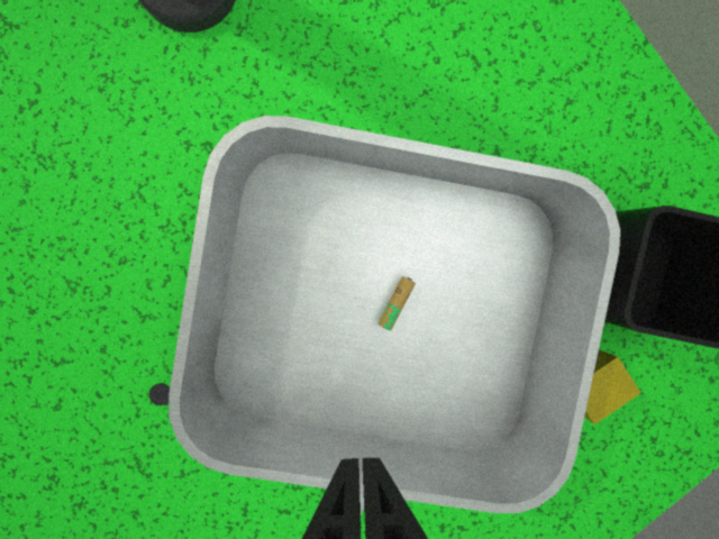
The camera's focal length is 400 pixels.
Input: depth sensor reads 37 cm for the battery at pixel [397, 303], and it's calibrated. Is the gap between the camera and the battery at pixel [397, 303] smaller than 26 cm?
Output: No.
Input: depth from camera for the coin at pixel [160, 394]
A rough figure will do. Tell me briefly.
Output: That's 38 cm.
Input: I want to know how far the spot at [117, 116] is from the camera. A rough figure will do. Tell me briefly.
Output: The camera is 37 cm from the spot at [117, 116].
